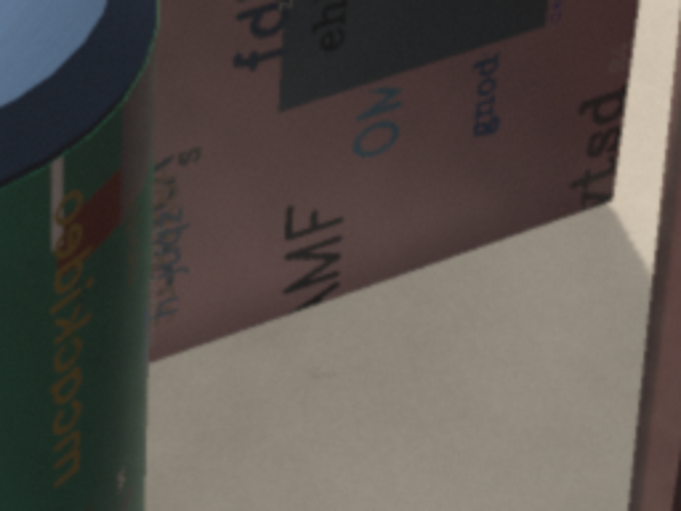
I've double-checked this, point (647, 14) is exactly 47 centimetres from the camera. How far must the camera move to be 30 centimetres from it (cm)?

17 centimetres.

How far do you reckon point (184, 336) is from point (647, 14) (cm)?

9.6 centimetres.

